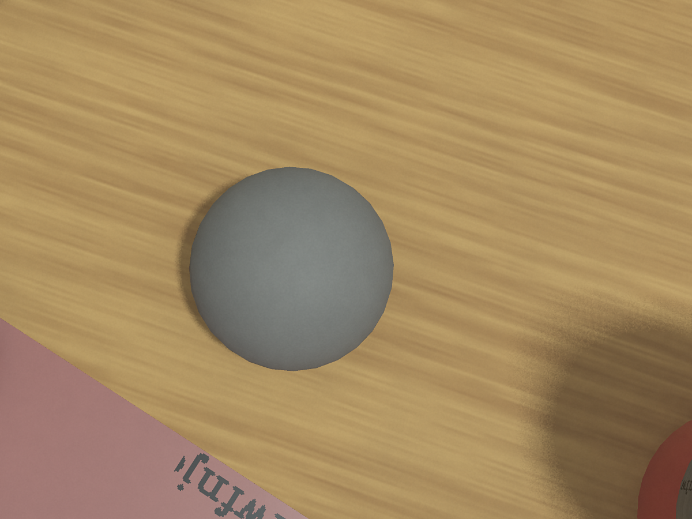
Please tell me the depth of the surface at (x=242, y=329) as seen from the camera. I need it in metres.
0.297
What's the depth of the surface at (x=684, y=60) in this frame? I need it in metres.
0.37
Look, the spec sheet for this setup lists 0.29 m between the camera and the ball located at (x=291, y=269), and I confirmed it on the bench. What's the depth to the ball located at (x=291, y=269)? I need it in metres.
0.29
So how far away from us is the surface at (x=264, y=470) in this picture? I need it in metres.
0.344
